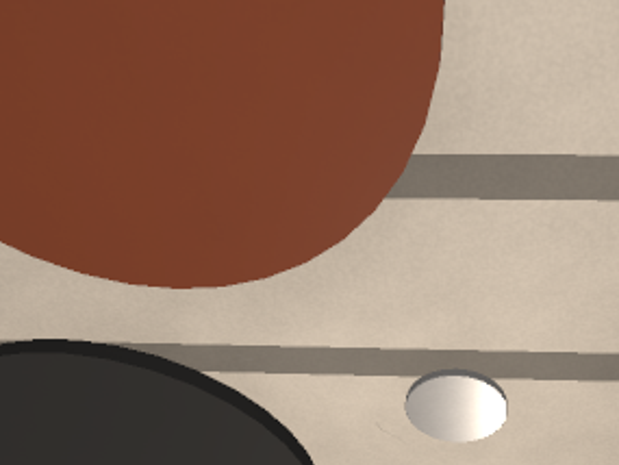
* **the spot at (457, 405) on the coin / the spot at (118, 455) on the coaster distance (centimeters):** 8
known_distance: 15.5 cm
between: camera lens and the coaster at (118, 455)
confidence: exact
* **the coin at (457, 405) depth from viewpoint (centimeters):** 12.6
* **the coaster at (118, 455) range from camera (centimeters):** 15.5
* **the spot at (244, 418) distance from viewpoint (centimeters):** 13.8
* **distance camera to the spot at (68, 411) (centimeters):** 14.8
